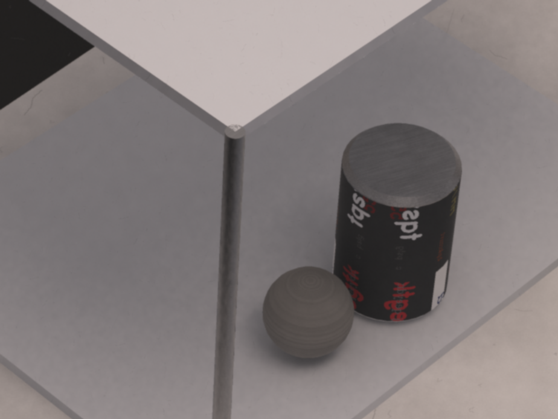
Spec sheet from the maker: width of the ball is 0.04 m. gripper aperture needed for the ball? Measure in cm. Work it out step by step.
Real size ≈ 4.0 cm (given)
Answer: 4.0 cm
